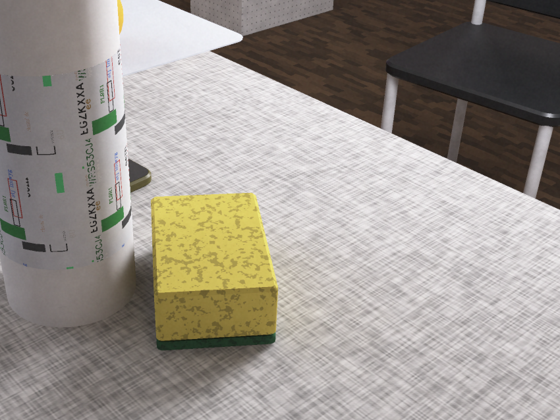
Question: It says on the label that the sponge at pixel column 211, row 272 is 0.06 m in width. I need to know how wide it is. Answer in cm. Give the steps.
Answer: Actual size = 6.0 cm (from the question)
No estimate is needed, so the answer is 6.0 cm.
